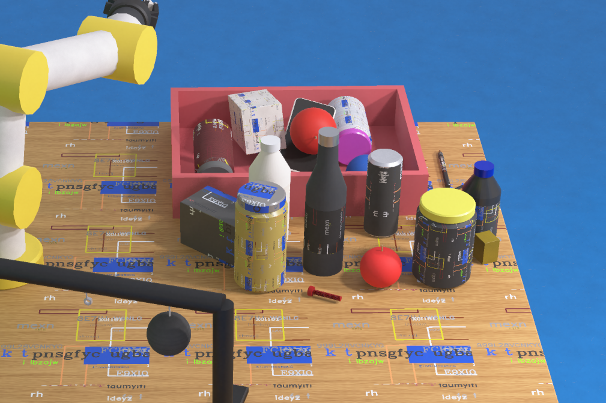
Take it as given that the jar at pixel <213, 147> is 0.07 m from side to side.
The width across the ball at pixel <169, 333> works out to 0.06 m.
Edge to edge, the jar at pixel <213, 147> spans 0.07 m.
